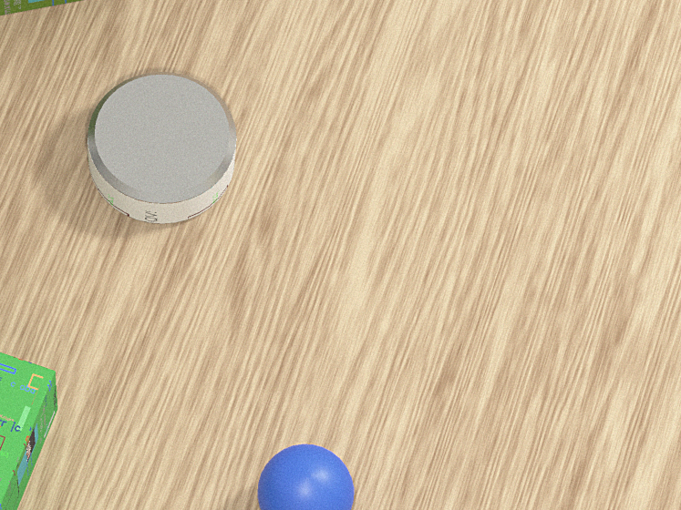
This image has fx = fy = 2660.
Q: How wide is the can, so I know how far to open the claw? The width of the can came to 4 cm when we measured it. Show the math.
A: True size ≈ 4.0 cm, as given
So the width is 4.0 cm.
